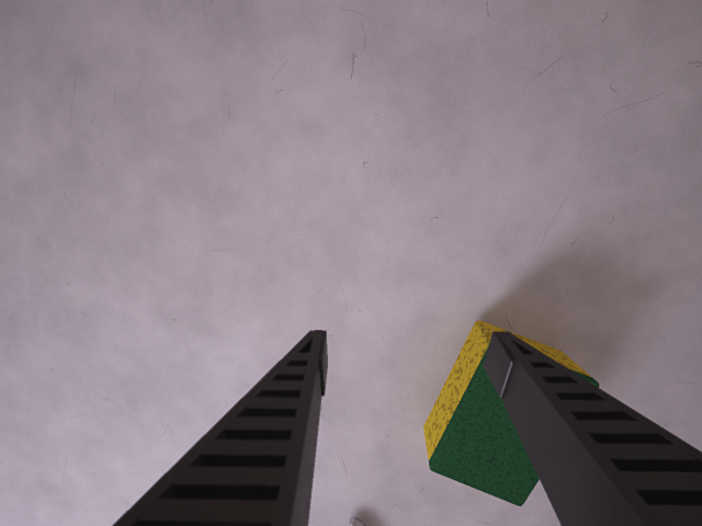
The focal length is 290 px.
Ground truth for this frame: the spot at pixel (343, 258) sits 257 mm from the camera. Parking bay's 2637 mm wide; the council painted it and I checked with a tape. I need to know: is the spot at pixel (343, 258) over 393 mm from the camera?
no
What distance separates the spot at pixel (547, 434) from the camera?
97 mm
